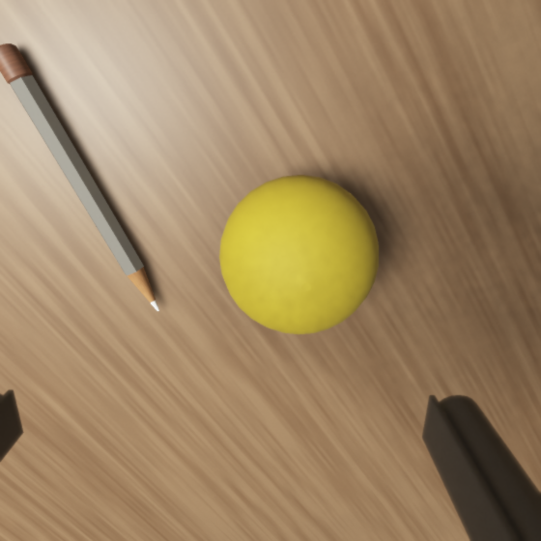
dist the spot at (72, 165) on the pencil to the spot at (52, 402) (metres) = 0.143
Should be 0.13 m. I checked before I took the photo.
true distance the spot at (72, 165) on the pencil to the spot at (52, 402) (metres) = 0.13
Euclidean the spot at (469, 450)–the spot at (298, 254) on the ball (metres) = 0.074
